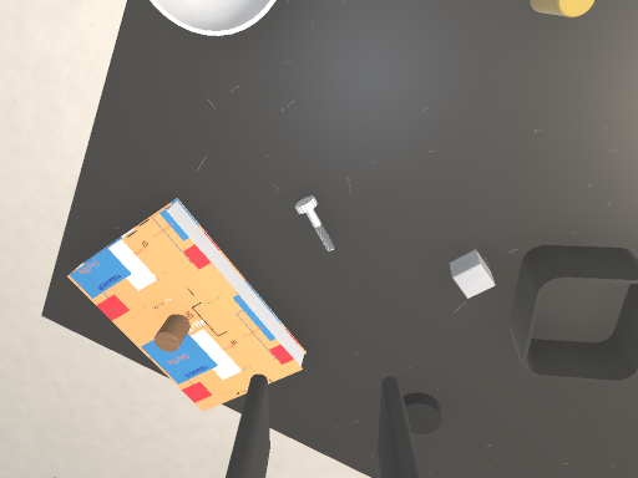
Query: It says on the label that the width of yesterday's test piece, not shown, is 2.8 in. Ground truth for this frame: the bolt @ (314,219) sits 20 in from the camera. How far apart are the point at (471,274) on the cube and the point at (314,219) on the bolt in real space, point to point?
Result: Straight line: 7 in.
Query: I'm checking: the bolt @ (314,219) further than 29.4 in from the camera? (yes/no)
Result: no
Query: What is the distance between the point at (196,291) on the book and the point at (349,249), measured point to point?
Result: 7.6 in
